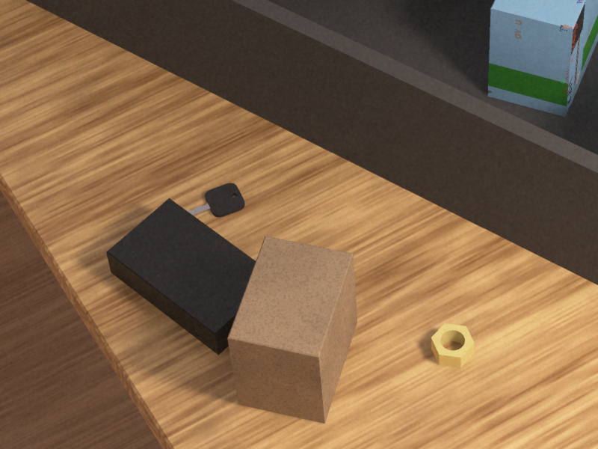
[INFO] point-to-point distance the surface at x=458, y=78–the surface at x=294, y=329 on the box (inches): 12
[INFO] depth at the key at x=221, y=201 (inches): 54
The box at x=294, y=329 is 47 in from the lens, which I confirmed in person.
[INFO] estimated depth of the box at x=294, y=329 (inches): 47
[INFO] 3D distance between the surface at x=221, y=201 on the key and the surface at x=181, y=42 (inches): 5
